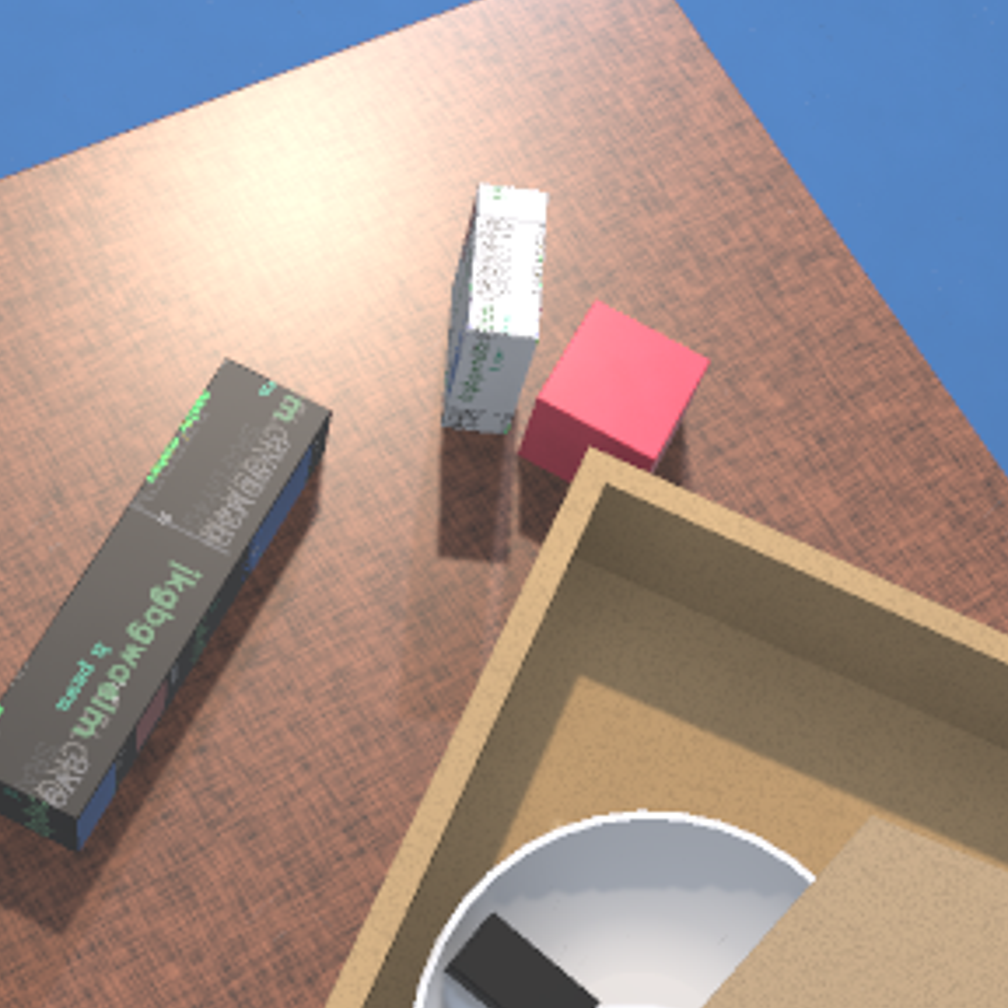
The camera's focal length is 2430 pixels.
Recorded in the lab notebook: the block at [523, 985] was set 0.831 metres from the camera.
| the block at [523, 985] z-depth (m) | 0.831 |
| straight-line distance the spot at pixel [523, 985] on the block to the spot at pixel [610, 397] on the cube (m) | 0.23 |
